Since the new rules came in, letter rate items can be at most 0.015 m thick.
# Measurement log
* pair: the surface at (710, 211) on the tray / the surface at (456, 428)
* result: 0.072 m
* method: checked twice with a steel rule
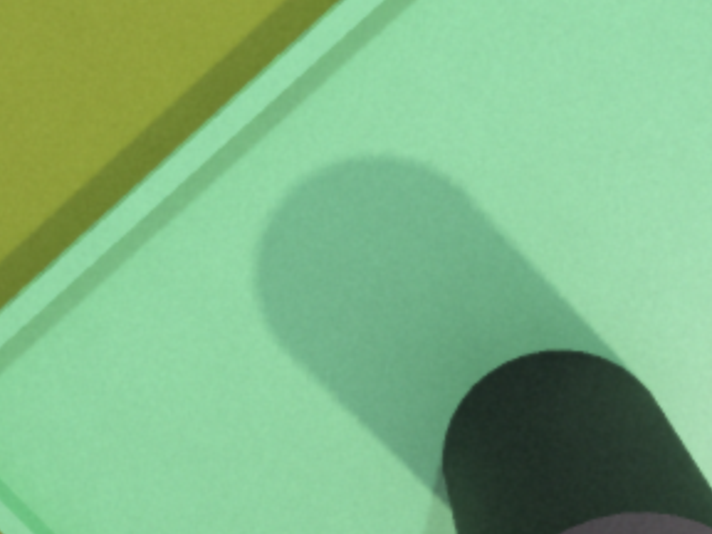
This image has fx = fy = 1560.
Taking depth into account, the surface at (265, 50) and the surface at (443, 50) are 0.038 m apart.
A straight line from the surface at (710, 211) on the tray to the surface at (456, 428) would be 0.072 m long.
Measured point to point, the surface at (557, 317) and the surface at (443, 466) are 0.042 m apart.
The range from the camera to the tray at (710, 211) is 0.34 m.
